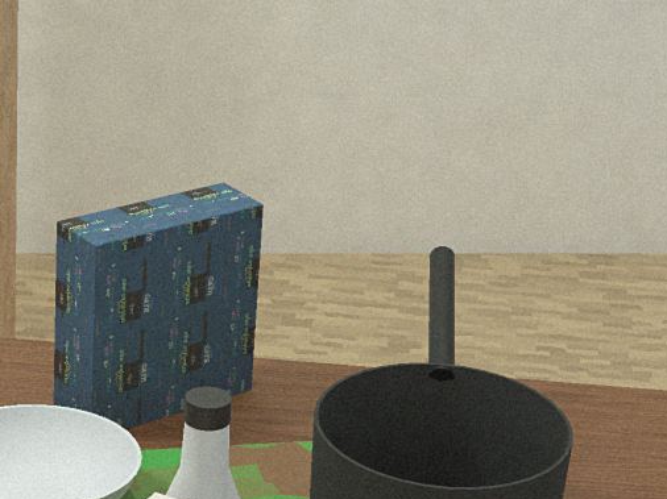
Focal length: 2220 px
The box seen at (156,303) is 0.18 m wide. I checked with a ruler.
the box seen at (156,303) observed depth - 1.86 m
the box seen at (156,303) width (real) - 0.18 m
